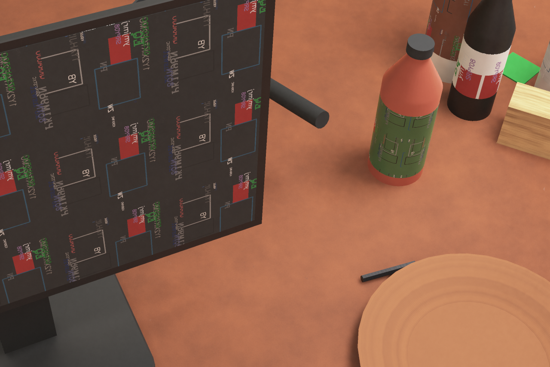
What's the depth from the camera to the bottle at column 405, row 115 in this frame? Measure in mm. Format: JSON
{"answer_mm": 1083}
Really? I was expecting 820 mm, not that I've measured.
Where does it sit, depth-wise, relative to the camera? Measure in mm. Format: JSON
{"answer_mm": 1083}
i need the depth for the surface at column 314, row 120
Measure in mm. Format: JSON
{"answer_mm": 1073}
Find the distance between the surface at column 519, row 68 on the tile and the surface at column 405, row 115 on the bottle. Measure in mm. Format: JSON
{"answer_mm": 324}
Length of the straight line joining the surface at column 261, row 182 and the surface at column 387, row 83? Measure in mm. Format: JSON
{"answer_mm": 224}
